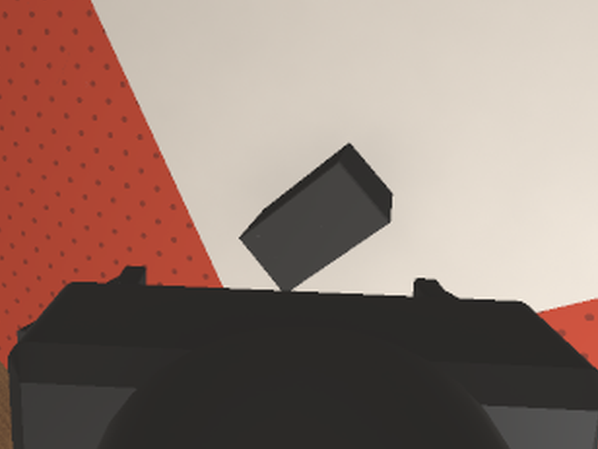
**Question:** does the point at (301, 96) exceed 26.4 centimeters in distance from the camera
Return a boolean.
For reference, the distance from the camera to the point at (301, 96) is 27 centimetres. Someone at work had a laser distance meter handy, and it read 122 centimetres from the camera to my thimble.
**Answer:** True

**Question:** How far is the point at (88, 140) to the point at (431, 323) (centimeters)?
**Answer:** Straight line: 27.2 centimeters.

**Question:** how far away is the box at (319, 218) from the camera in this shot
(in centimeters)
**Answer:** 24 centimeters.

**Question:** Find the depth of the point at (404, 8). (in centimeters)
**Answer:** 24.4 centimeters from the camera.

